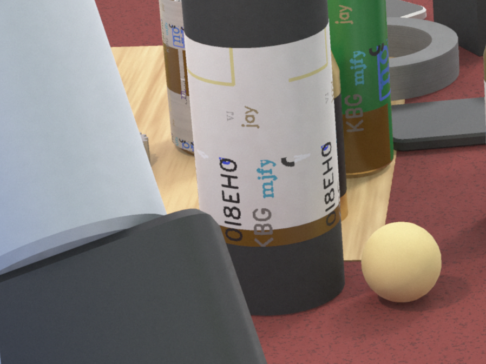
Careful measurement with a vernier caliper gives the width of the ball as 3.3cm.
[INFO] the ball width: 3.3cm
